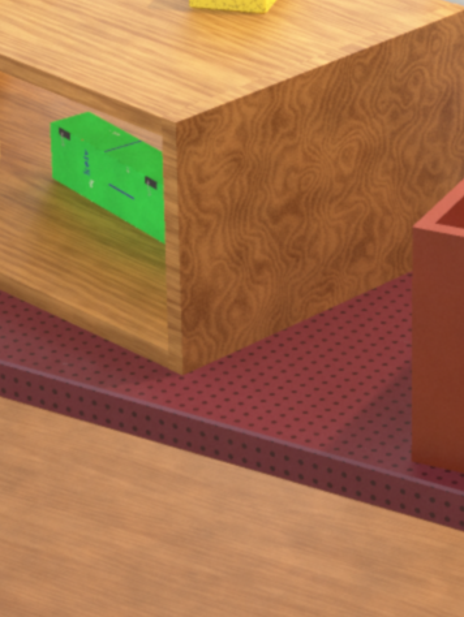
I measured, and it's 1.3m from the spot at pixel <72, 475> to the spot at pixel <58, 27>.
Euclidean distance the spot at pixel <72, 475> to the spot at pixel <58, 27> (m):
1.3
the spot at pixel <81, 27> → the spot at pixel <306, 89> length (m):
0.18
